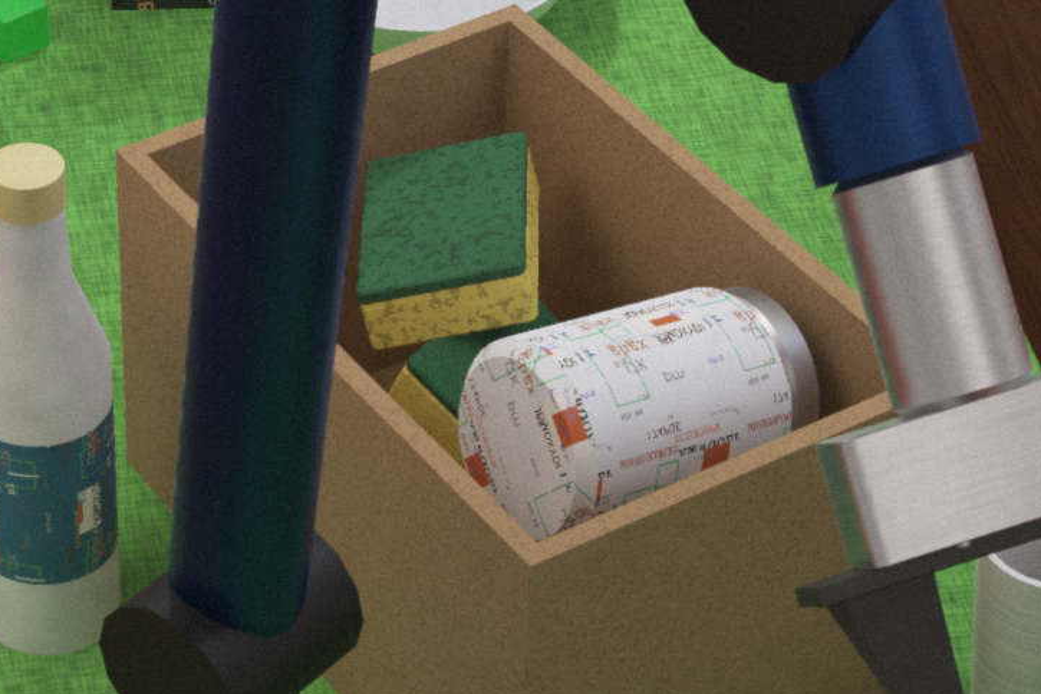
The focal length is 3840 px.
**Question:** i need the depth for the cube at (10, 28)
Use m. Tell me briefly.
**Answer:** The z-distance from the camera to the cube at (10, 28) is 1.91 metres.

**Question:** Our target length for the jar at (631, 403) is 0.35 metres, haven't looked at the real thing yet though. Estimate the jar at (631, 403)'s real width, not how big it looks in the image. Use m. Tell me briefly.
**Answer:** The width across the jar at (631, 403) works out to 0.07 metres.

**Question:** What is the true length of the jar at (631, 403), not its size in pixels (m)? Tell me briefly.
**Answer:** The span of the jar at (631, 403) along its longest direction is 0.14 metres.

